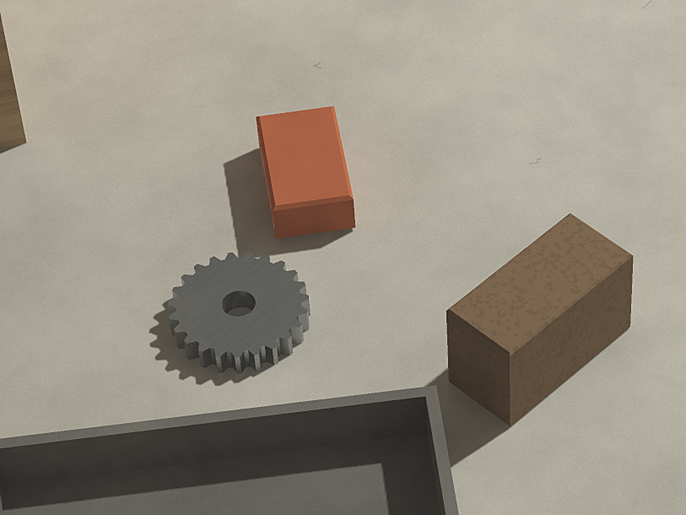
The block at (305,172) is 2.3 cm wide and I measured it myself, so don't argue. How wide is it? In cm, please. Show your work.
True span = 2.3 cm (given)
Answer: 2.3 cm
